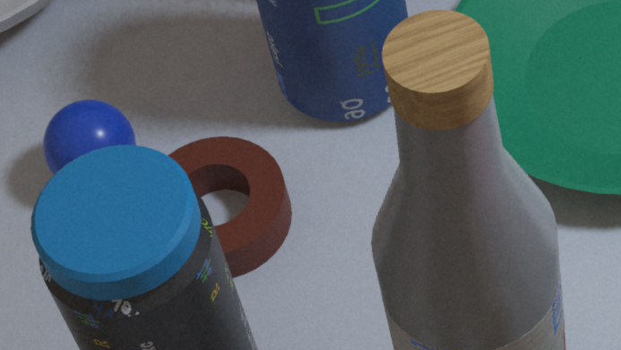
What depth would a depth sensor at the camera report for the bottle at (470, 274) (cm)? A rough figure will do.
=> The distance between the lens and the bottle at (470, 274) is 53 cm.
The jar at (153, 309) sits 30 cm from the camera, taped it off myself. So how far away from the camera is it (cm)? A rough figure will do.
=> The distance from the camera to the jar at (153, 309) is 30 cm.
